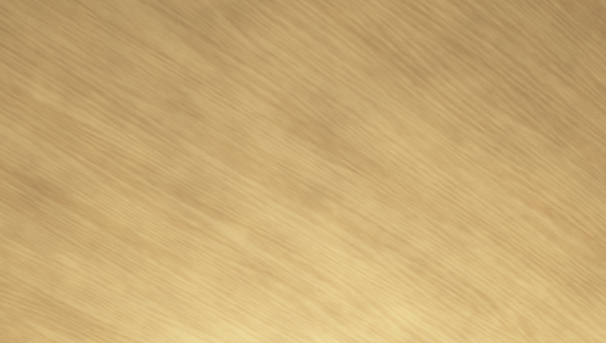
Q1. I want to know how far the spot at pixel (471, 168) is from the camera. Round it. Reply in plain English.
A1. Seen from the camera, the spot at pixel (471, 168) lies at a depth of 45 cm.

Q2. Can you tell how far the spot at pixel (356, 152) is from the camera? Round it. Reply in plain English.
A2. The spot at pixel (356, 152) has a depth from the camera of 43 cm.

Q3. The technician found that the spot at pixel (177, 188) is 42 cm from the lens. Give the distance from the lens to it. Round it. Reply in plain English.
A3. Relative to the camera, the spot at pixel (177, 188) sits at a depth of 42 cm.

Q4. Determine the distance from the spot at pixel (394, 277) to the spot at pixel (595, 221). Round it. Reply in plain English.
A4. Taking depth into account, the spot at pixel (394, 277) and the spot at pixel (595, 221) are 14 cm apart.

